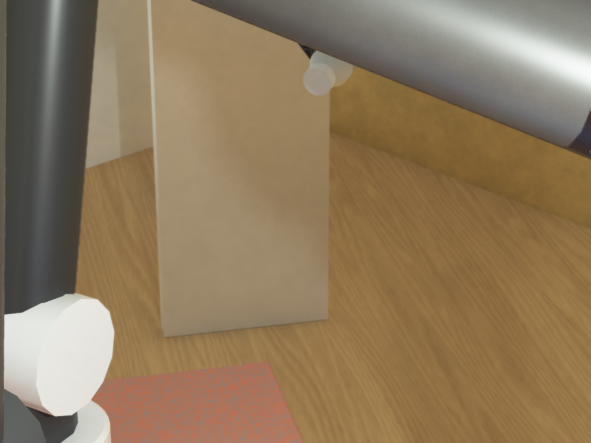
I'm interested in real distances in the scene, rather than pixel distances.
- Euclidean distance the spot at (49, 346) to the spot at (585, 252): 2340mm.
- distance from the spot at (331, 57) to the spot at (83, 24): 440mm.
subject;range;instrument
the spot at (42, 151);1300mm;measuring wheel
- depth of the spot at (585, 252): 3716mm.
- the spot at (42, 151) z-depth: 1300mm.
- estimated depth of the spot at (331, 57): 1720mm.
